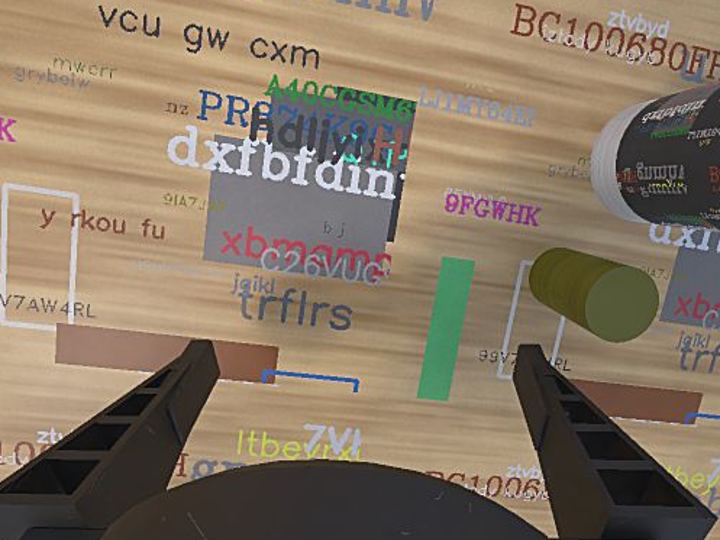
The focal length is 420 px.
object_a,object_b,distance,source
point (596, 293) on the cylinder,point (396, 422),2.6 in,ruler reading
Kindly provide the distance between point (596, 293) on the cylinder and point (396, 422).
2.6 in
